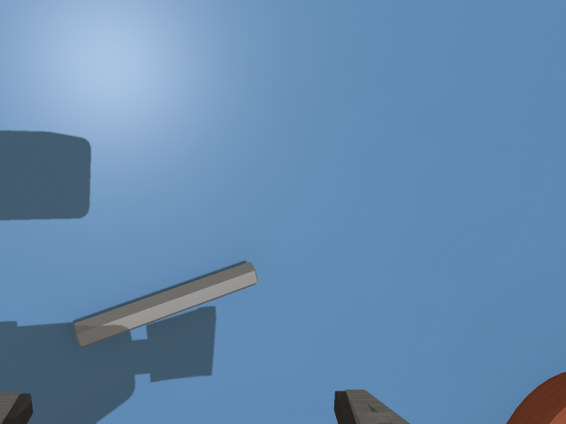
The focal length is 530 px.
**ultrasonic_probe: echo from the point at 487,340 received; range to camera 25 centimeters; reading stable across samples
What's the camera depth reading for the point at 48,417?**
About 17.6 centimeters

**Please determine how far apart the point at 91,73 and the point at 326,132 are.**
About 8.6 centimeters

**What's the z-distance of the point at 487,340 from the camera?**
25 centimeters

